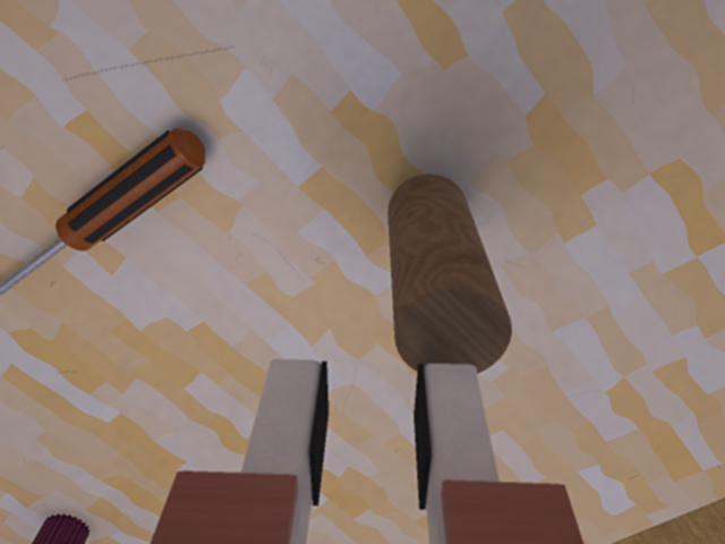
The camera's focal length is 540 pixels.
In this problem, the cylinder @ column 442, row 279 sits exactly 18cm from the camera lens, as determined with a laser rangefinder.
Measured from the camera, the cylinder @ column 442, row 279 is 18cm away.
